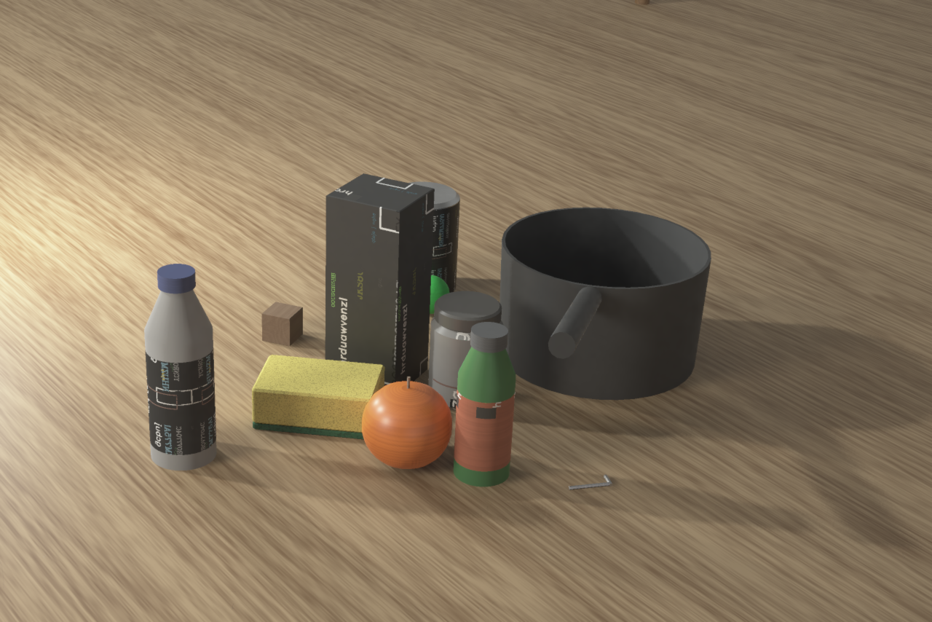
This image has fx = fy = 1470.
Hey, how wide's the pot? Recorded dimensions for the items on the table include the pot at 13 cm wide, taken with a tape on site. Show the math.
Actual size = 13.0 cm (your figure)
There's nothing to calculate: the width is 13.0 cm.
